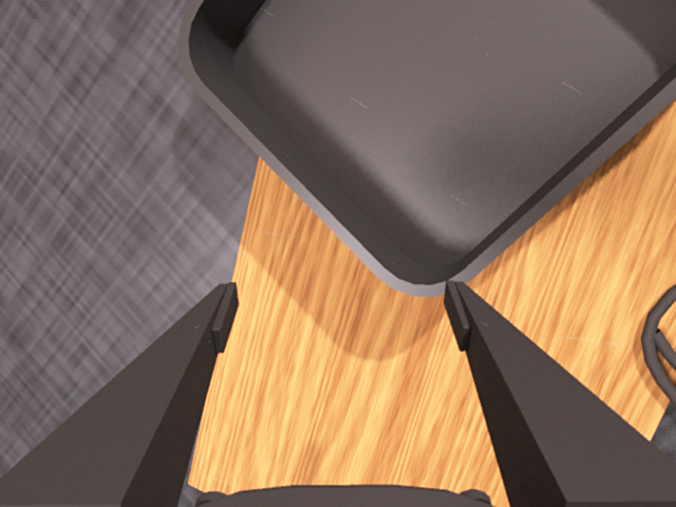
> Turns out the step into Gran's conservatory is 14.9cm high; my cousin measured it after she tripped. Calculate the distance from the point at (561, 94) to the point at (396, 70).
7.7cm.
